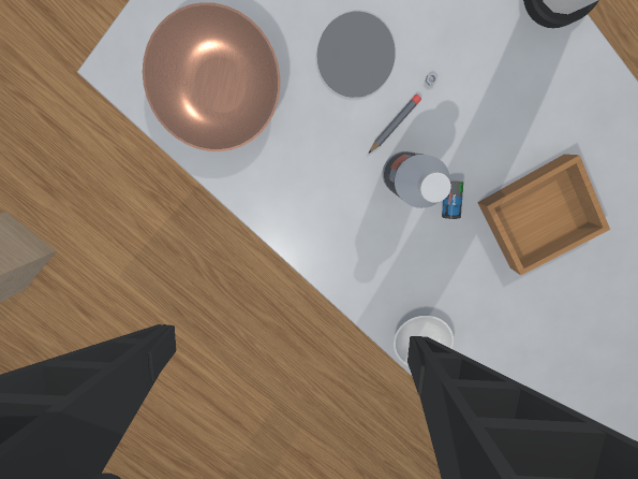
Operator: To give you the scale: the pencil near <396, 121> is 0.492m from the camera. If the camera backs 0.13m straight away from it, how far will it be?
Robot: 0.622m.
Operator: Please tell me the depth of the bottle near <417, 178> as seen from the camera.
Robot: Approx. 0.387m.
